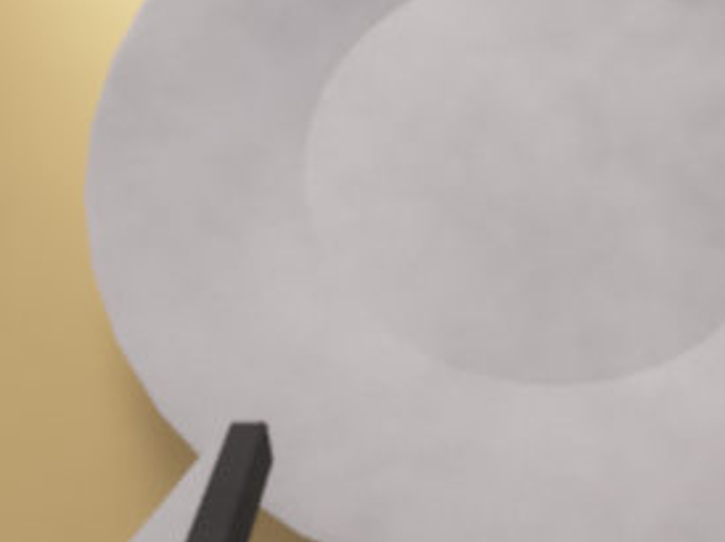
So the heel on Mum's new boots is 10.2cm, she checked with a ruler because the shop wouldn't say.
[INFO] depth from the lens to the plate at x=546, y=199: 24.9cm
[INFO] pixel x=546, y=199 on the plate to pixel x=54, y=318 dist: 12.6cm
